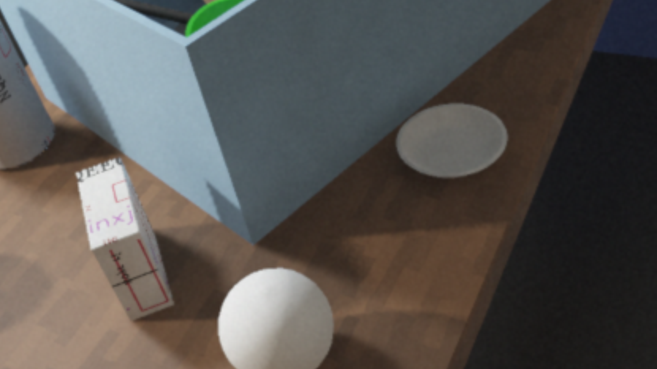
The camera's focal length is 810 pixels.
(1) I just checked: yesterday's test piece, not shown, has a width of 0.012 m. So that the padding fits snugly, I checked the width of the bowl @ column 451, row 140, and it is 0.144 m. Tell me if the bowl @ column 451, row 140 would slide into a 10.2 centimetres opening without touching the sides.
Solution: No
